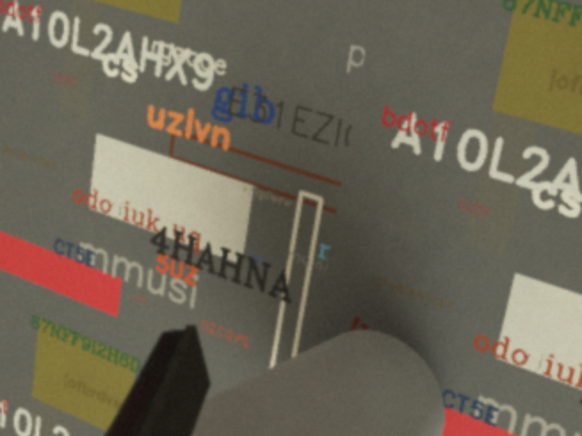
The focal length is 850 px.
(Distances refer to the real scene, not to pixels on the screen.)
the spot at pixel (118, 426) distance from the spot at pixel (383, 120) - 176 mm
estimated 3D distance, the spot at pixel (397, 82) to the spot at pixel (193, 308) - 120 mm
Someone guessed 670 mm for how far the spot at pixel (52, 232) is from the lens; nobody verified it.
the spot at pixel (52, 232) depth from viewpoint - 358 mm
